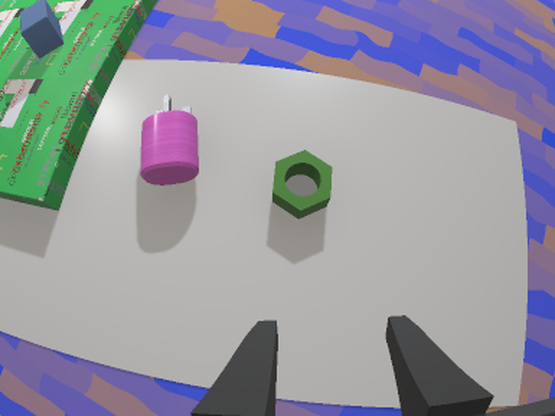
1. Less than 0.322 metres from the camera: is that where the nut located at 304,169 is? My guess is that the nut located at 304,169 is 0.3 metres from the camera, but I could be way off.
Yes
